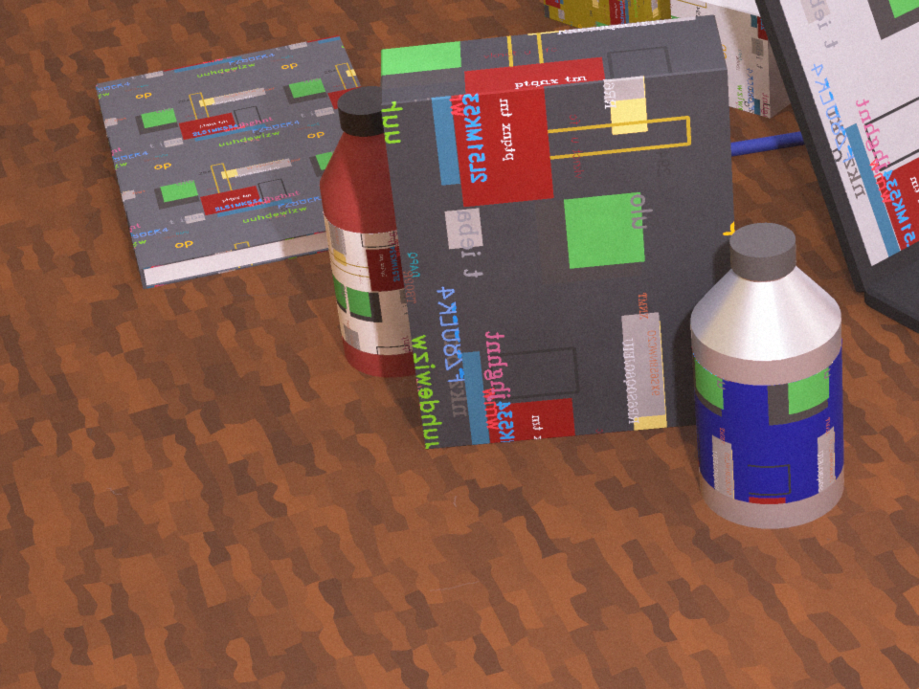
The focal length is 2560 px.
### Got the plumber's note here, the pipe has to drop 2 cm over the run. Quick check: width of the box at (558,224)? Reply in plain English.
Probably around 16.2 cm.

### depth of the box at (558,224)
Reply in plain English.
Close to 124.2 cm.

